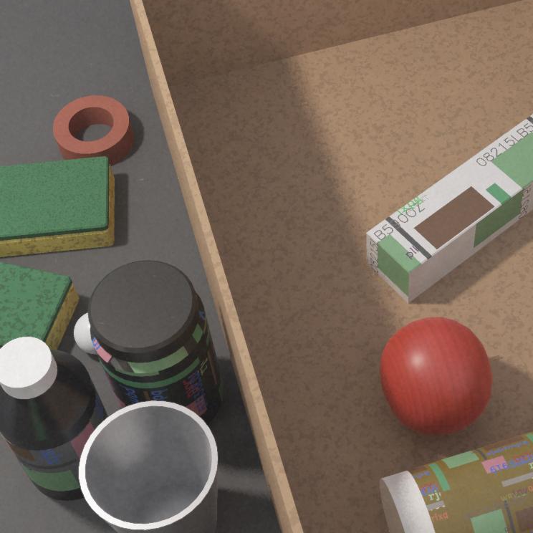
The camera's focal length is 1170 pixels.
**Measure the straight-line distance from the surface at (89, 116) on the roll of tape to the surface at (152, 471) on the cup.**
Approximately 29.1 centimetres

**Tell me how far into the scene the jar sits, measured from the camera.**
Approximately 62.1 centimetres

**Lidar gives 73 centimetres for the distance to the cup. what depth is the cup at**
73 centimetres

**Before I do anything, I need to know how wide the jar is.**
Approximately 6.7 centimetres

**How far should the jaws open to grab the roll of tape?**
Approximately 6.1 centimetres

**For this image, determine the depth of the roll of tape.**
Approximately 91.1 centimetres

